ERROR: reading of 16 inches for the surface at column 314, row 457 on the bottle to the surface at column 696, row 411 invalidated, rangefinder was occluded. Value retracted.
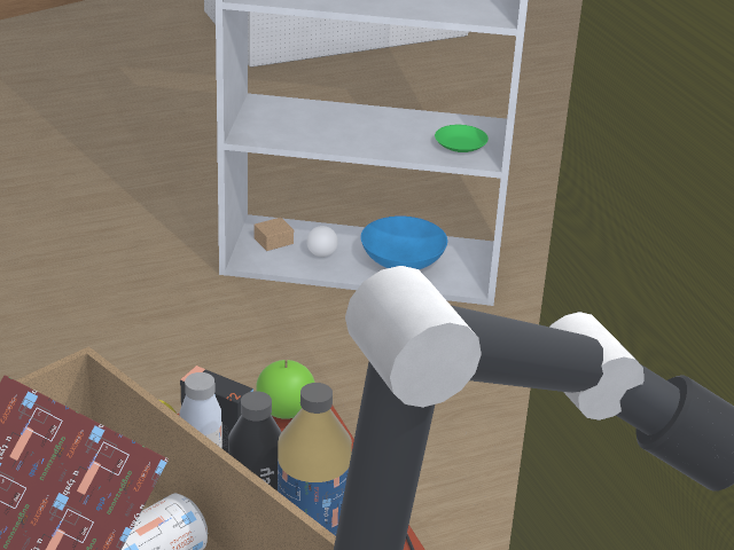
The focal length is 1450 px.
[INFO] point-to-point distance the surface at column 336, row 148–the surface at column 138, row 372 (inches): 23
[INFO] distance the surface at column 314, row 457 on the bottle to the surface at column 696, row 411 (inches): 15
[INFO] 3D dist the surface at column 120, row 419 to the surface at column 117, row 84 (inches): 95
